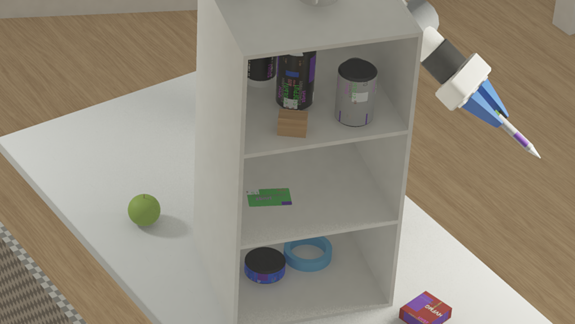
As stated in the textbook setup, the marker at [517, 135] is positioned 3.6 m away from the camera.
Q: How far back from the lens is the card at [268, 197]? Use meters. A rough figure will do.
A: About 3.5 m
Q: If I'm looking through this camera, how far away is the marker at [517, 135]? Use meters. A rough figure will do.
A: 3.6 m
